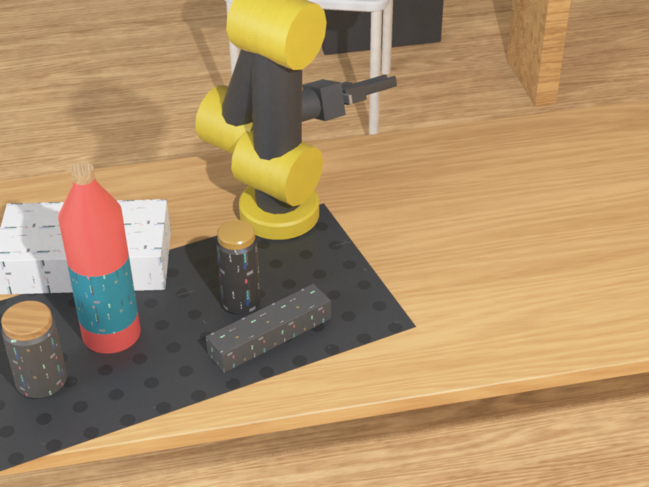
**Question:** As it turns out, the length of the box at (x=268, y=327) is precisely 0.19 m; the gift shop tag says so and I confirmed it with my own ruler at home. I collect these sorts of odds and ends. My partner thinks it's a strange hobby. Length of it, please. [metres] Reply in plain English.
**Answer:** 0.19 m, going by the figure you gave.

